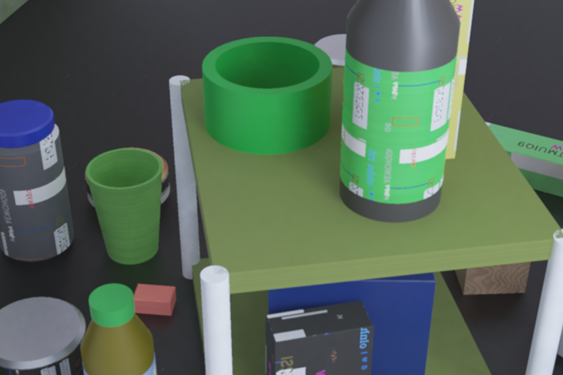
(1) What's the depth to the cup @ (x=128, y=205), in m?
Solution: 0.842 m.
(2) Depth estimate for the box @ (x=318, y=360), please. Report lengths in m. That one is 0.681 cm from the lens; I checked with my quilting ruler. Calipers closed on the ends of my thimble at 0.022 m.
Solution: 0.681 cm can't be right. It looks like about 0.681 m.
